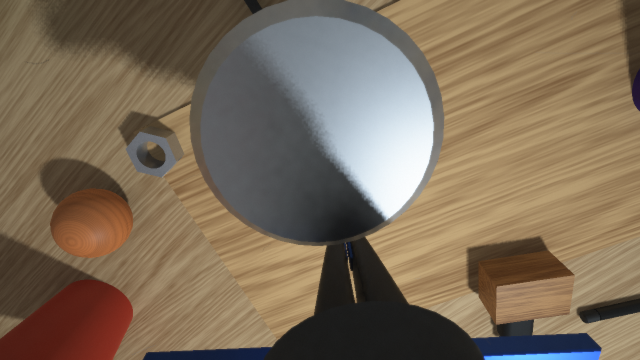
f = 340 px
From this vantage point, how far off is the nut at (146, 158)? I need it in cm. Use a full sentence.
Measured from the camera, the nut at (146, 158) is 20.7 cm away.
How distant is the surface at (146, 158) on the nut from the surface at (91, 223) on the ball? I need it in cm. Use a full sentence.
The 3D distance between the surface at (91, 223) on the ball and the surface at (146, 158) on the nut comes to 4.7 cm.
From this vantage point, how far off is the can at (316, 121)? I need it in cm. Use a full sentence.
The camera is separated from the can at (316, 121) by 8.2 cm.
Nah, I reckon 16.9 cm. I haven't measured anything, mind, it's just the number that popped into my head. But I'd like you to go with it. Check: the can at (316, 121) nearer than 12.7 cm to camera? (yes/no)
yes
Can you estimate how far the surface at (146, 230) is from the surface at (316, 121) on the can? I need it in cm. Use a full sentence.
In the real scene, the surface at (316, 121) on the can and the surface at (146, 230) are separated by 20.4 cm, point to point.
